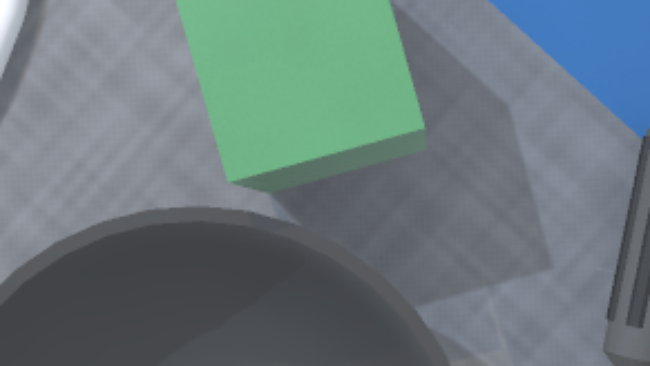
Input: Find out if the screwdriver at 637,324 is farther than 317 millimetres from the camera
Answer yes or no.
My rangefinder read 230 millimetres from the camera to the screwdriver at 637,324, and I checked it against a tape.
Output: no
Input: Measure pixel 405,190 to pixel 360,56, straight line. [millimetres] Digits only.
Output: 62
